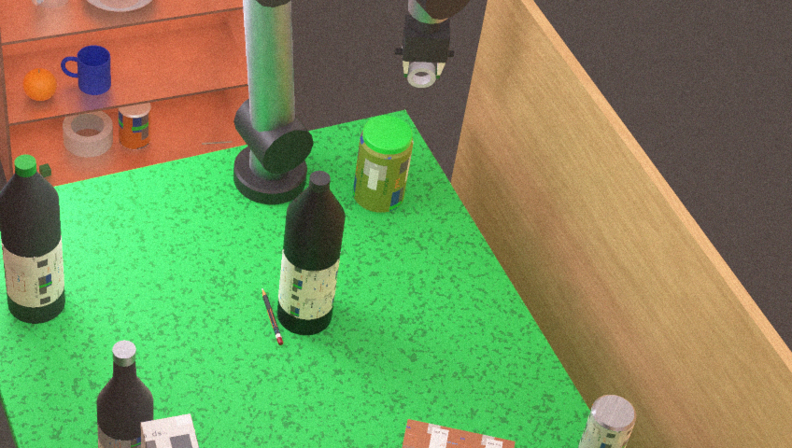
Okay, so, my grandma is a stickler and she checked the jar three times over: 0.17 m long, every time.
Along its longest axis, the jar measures 0.17 m.
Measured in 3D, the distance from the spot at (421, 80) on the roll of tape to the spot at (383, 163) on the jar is 0.23 m.
